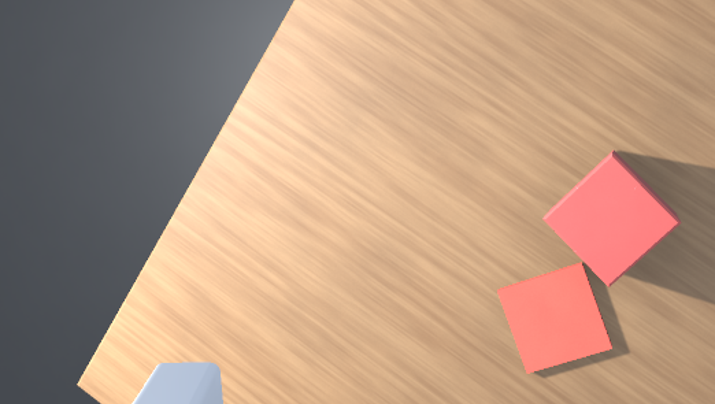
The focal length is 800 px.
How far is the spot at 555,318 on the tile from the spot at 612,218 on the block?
approx. 3.2 in
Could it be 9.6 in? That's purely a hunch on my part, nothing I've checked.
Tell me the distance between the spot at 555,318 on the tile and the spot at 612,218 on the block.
approx. 3.2 in
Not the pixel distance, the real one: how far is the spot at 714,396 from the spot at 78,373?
approx. 44.5 in
